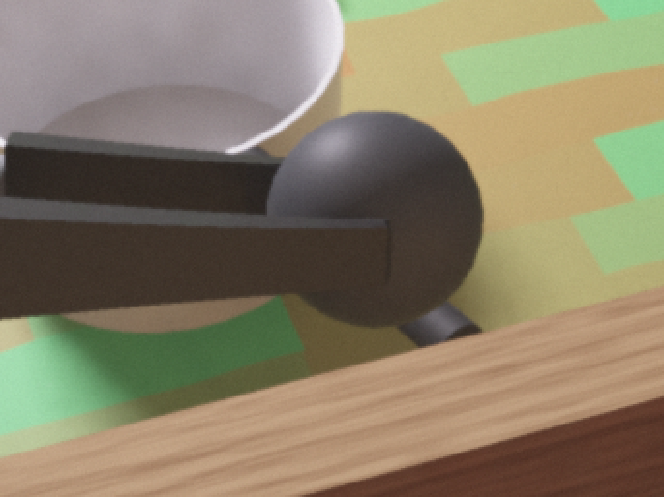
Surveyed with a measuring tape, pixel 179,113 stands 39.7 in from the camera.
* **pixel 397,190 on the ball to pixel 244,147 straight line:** 15.1 in.
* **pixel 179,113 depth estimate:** 39.7 in.
